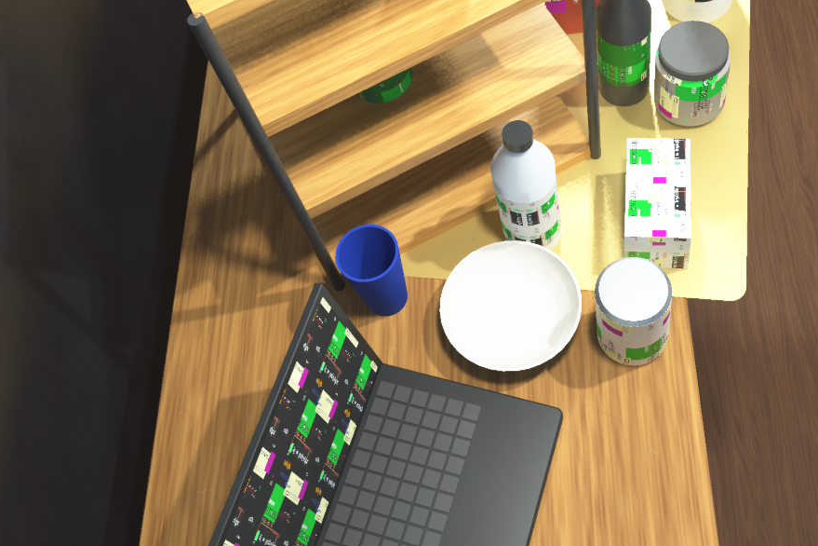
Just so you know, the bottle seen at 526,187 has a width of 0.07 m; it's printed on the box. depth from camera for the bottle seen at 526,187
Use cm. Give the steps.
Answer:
Real size = 7.0 cm, as given
Opposite edges: (495, 189), (555, 182)
Size in pixels = √((555 − 495)² + (189 − 182)²) = 60 px
Focal length ≈ 1060 px
Depth = focal length × real size / size in pixels = 1060 × 7.0 / 60 = 123.7 cm
